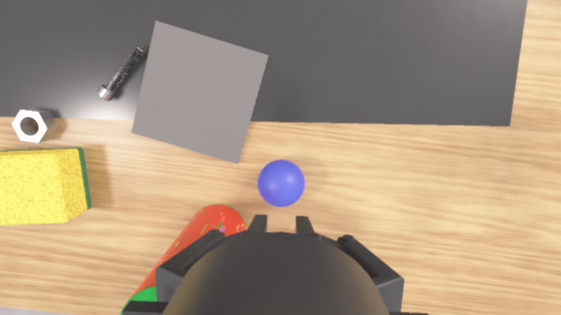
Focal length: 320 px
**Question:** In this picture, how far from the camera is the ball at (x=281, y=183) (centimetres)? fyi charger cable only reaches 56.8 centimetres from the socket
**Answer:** 24.6 centimetres

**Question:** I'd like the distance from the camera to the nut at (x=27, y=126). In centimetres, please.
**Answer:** 27.3 centimetres

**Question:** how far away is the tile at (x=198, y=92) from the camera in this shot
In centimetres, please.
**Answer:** 26.8 centimetres

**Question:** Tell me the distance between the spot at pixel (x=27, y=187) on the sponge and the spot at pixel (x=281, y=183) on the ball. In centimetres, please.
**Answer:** 20.3 centimetres

